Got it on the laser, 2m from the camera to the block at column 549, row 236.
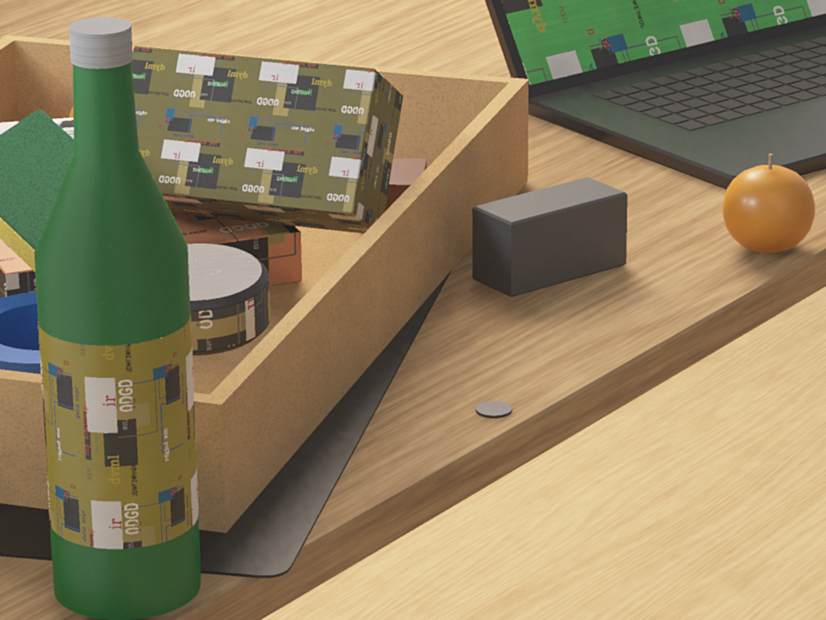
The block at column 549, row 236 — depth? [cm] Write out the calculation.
Distance from the camera ≈ 200.0 cm (your figure)
So the depth is 200.0 cm.
